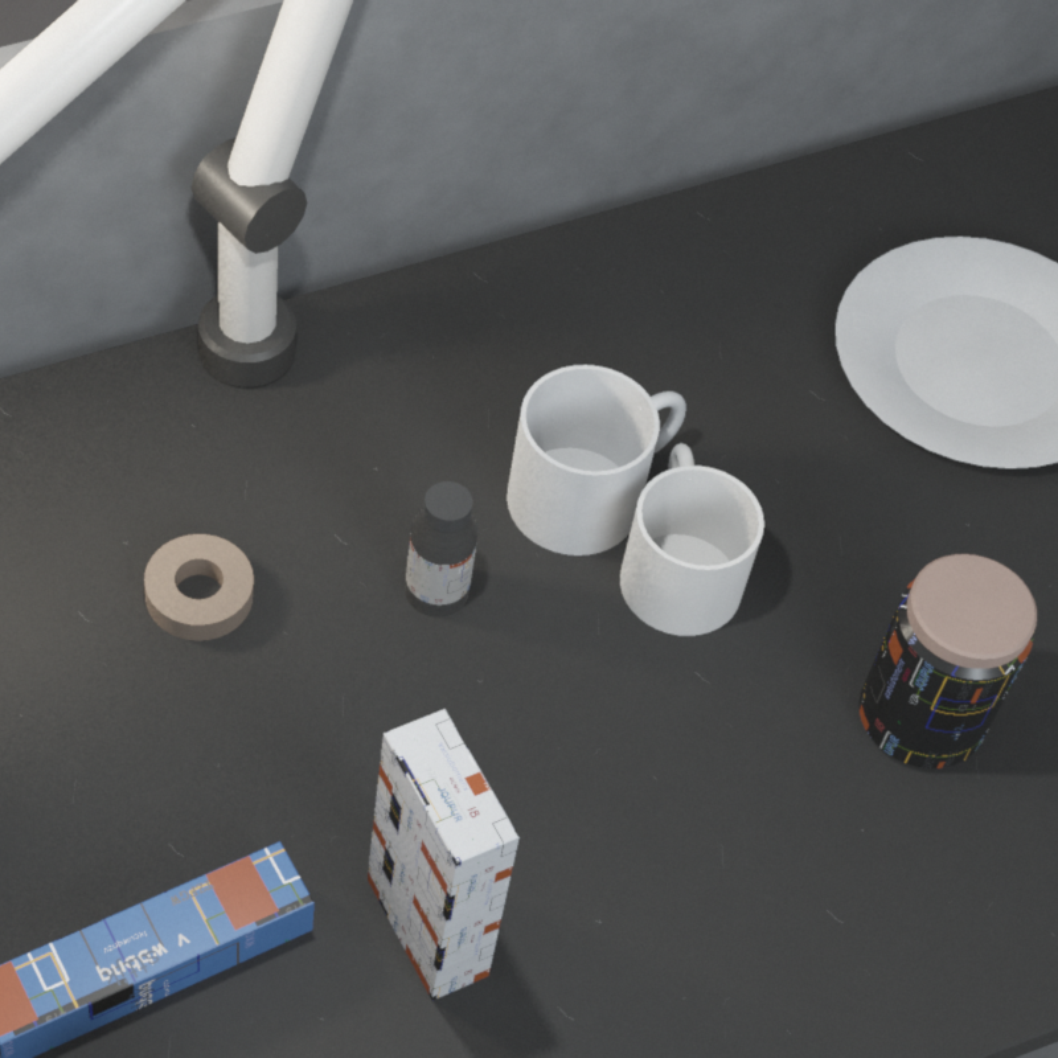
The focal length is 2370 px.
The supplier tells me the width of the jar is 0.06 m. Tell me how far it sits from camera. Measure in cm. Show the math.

True span = 6.0 cm (given)
Edge pixels: (887, 631), (1008, 691)
Span in the image = sqrt((1008 - 887)^2 + (691 - 631)^2) = 135 px
Distance from the camera = focal length * true span / span in the image = 2370 * 6.0 / 135 = 105.3 cm
